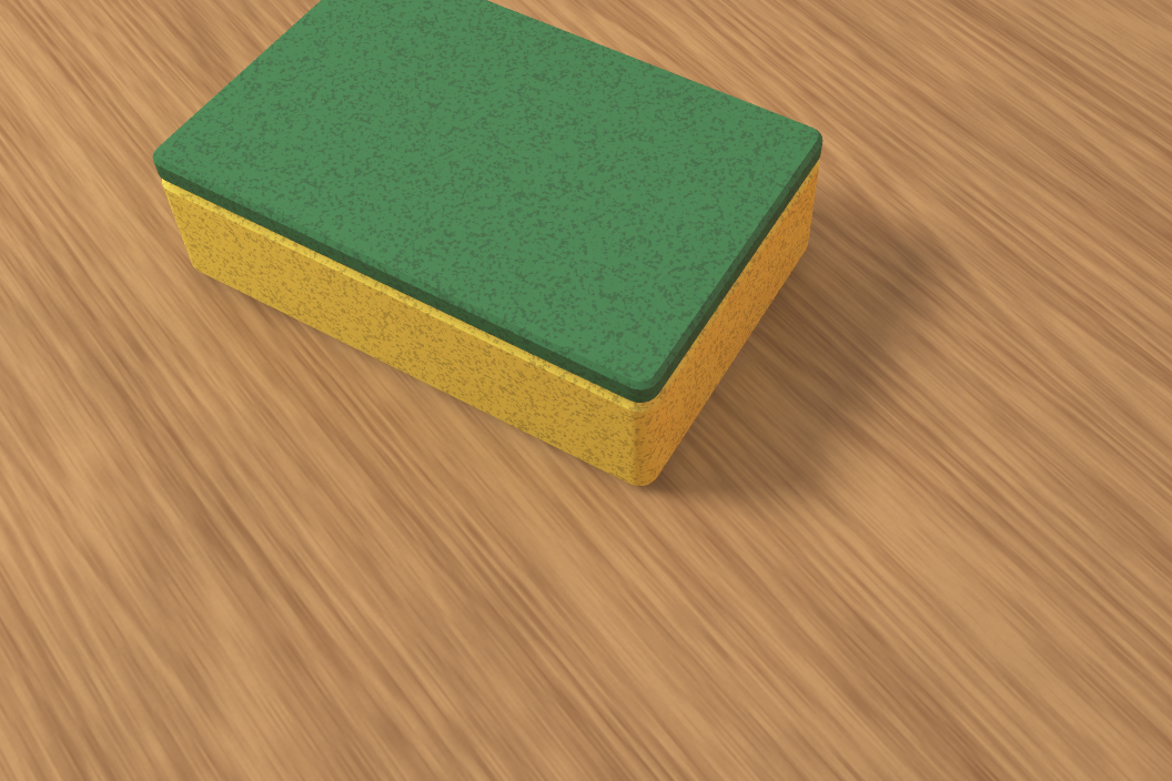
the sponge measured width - 8 centimeters
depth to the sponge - 27.3 centimeters
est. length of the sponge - 11.9 centimeters
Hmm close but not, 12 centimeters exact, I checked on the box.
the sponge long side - 12 centimeters
